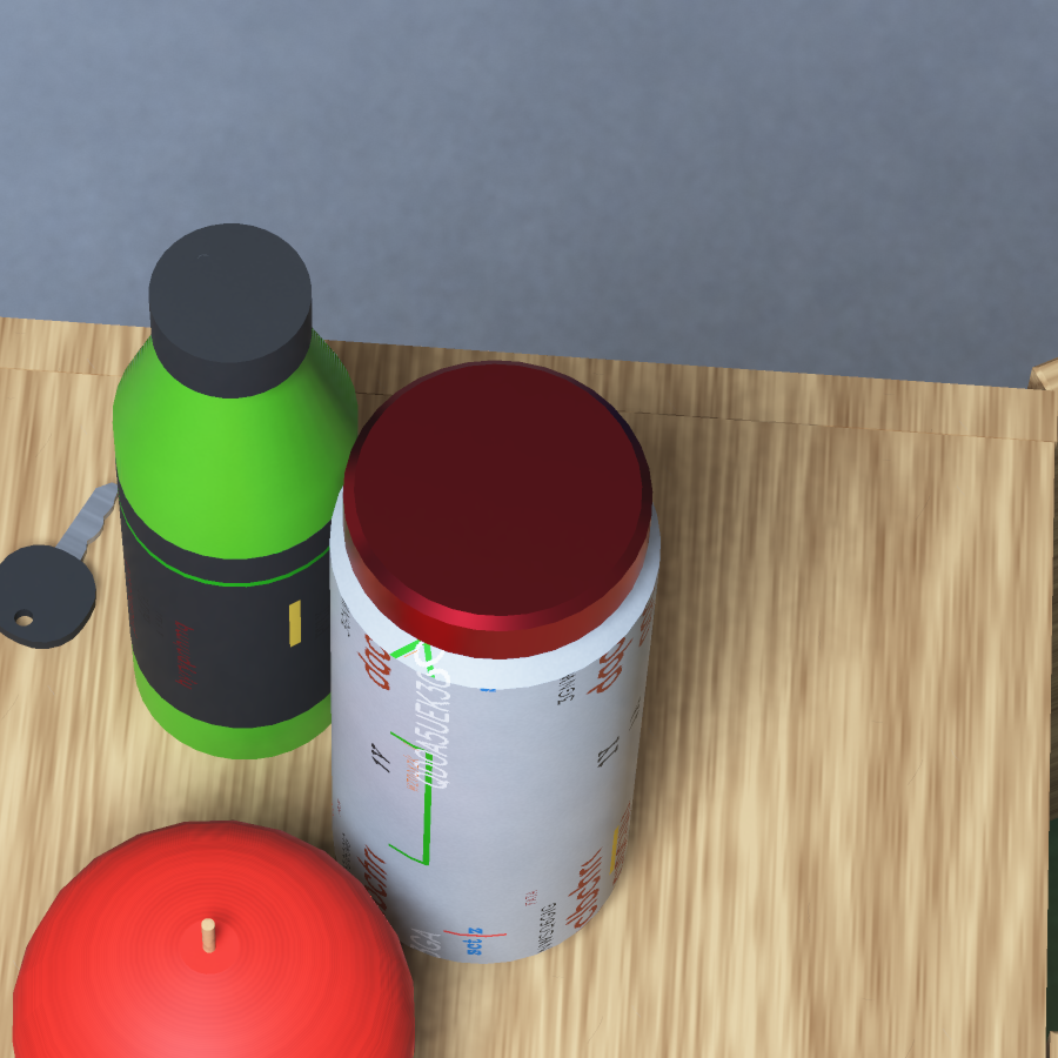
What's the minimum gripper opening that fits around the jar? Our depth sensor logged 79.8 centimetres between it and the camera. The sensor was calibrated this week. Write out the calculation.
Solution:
Depth ≈ 79.8 cm (as stated)
Edges: (330, 661), (648, 661)
Apparent size = 648 − 330 = 318 px
Focal length ≈ 4940 px
Actual size = depth × apparent size ÷ focal length = 79.8 × 318 ÷ 4940 = 5.1 cm
